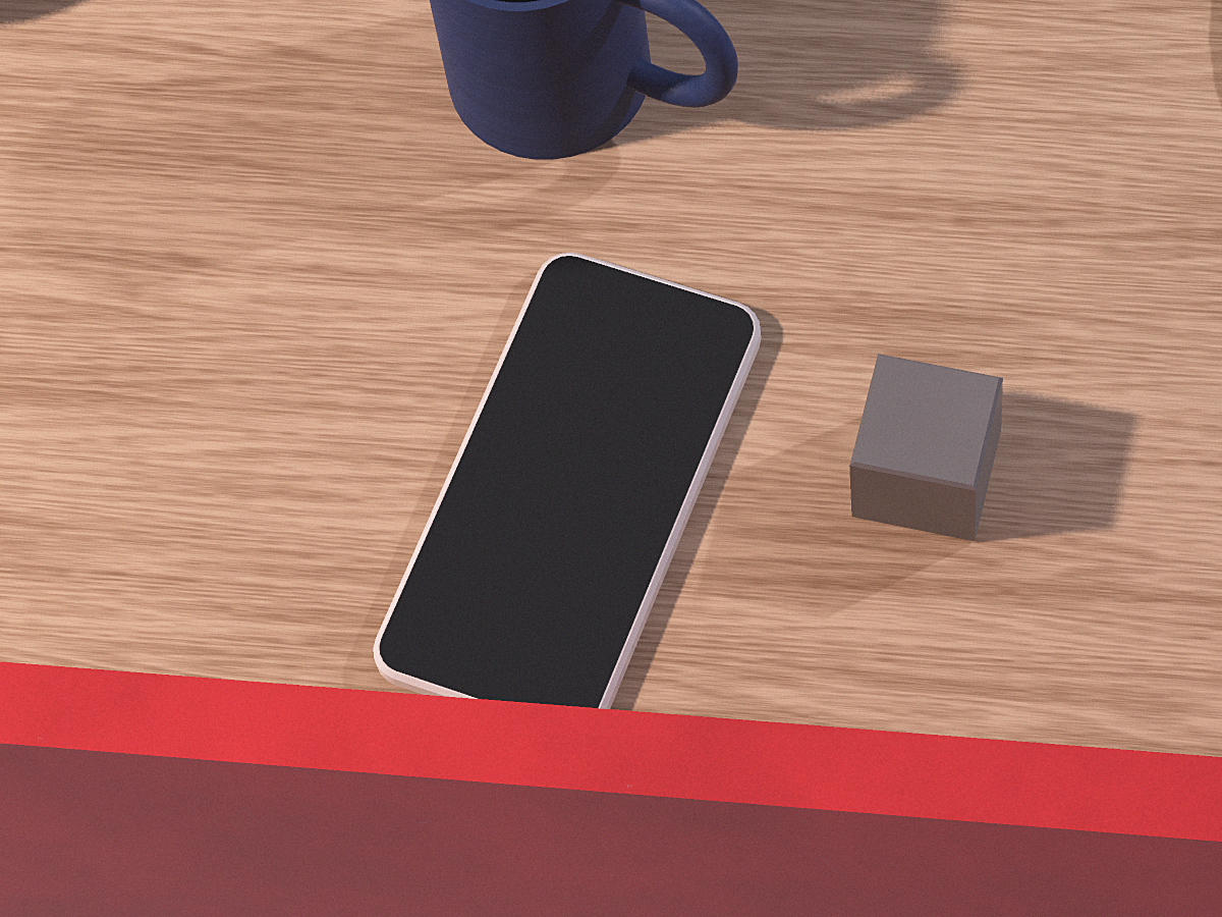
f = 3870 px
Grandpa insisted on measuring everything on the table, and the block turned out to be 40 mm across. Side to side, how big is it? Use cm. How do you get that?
Actual size = 4.0 cm (as stated)
There's nothing to calculate: the width is 4.0 cm.
